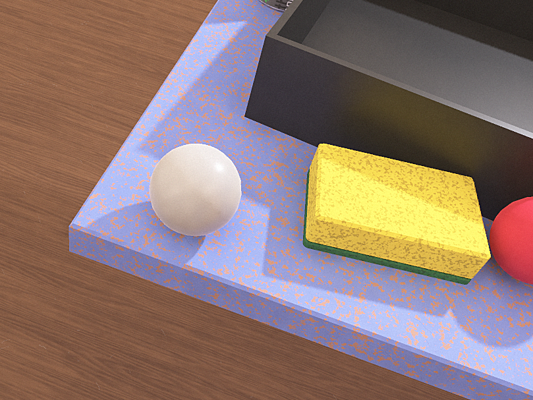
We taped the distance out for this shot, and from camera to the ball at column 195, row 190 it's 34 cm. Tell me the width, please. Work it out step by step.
Distance from the camera = 34.0 cm (your figure)
Edges: (149, 189), (240, 189)
Apparent span = 240 − 149 = 91 px
Focal length ≈ 580 px
Real span = distance from the camera × apparent span / focal length = 34.0 × 91 / 580 = 5.3 cm
